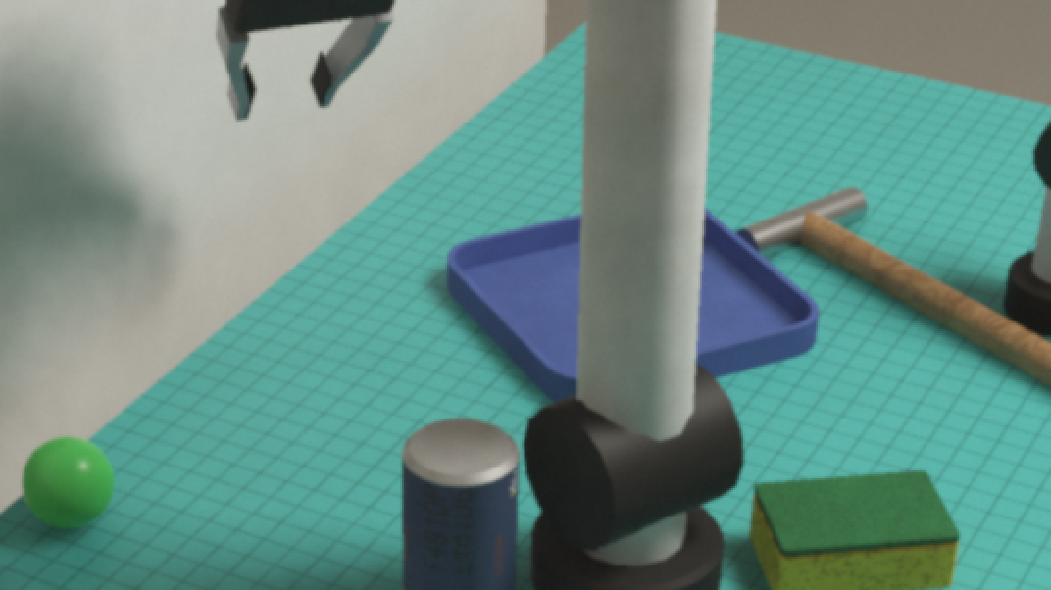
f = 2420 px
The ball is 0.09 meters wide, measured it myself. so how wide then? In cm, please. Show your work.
Real size = 9.0 cm, as given
No estimate is needed, so the answer is 9.0 cm.
